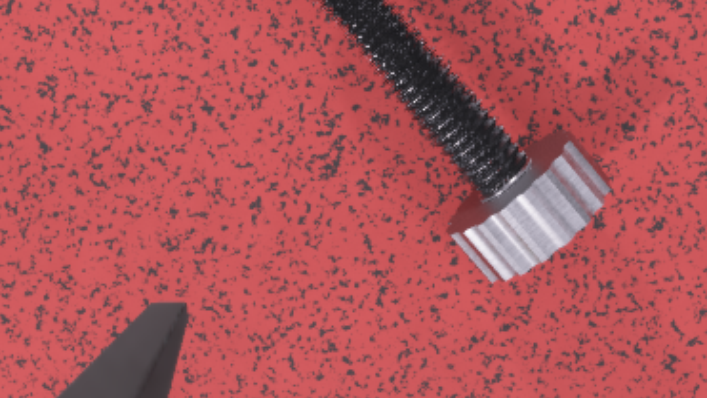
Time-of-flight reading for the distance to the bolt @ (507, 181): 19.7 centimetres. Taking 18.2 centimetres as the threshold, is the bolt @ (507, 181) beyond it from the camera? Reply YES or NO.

YES

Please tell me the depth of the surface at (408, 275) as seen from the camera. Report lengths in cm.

22.7

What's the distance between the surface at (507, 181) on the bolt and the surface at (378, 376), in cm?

6.5

